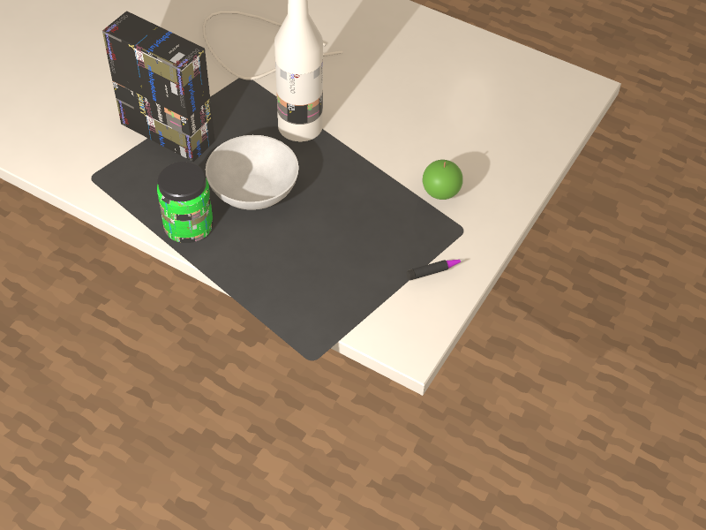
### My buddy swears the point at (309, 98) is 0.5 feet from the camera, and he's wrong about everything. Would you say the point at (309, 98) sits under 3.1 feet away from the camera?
no

